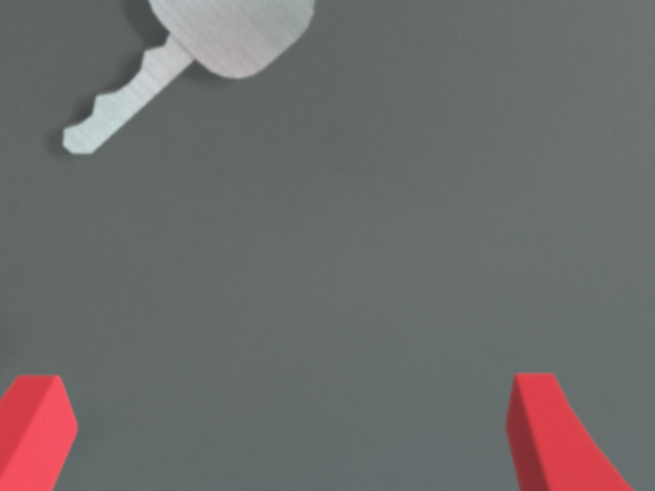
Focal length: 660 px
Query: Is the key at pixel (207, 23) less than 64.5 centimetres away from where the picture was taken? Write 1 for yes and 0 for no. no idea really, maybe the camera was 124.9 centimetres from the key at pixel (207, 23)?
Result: 1
